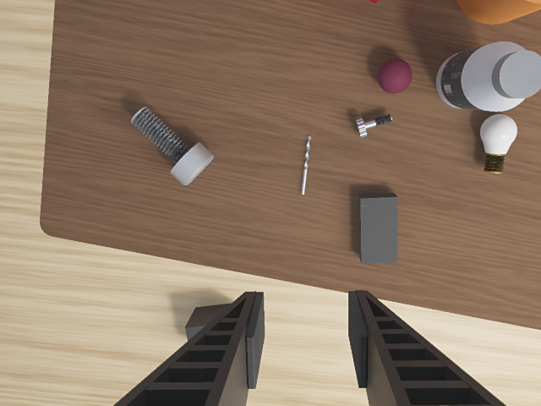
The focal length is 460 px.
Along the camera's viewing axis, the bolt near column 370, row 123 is 40 cm out.
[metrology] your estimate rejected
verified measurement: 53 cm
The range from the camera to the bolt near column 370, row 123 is 53 cm.
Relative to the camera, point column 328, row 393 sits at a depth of 63 cm.
